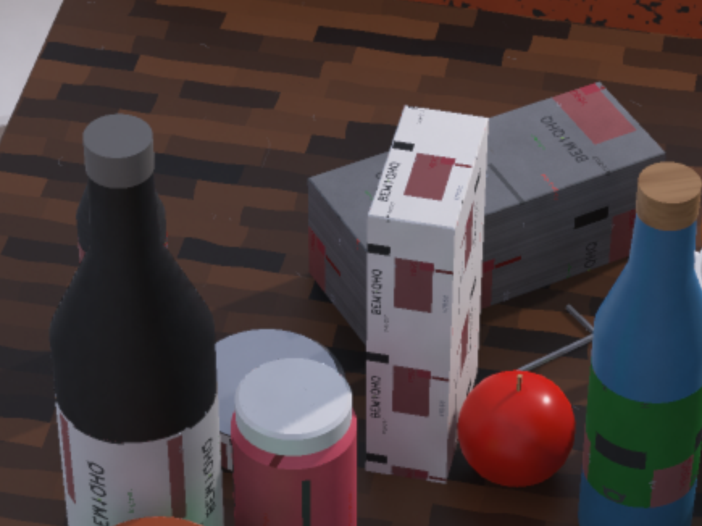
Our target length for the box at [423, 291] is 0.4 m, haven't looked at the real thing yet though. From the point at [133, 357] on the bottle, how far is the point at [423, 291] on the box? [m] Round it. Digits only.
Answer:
0.2
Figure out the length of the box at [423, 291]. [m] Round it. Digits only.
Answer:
0.2
